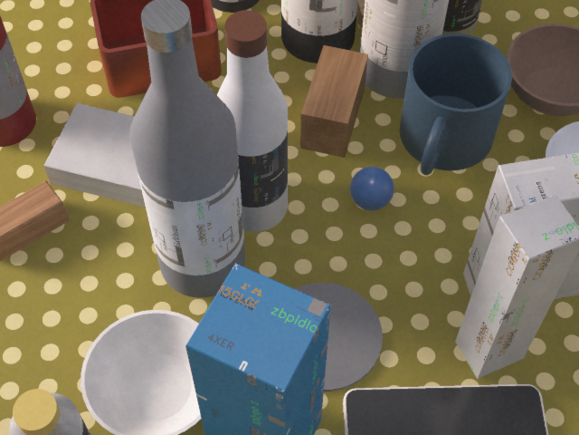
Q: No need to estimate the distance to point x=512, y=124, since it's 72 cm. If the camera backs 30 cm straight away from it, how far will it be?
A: 102 cm.
